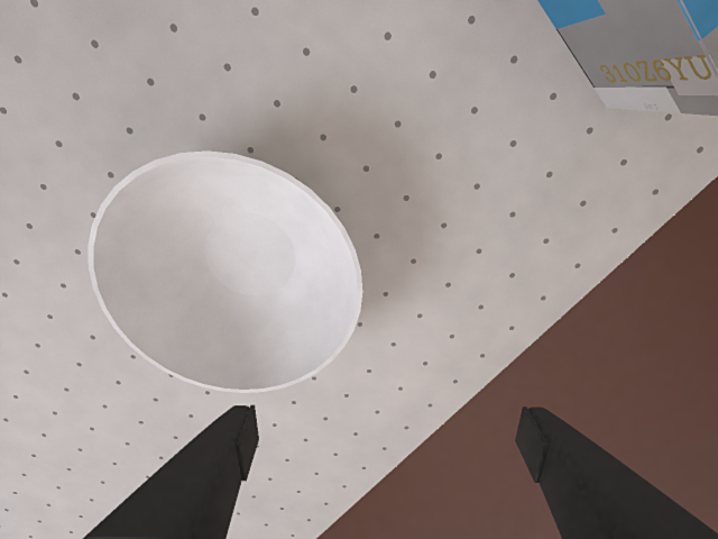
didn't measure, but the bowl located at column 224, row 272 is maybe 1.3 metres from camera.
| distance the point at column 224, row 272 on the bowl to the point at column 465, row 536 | 1.766 metres |
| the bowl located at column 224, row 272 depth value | 0.278 metres |
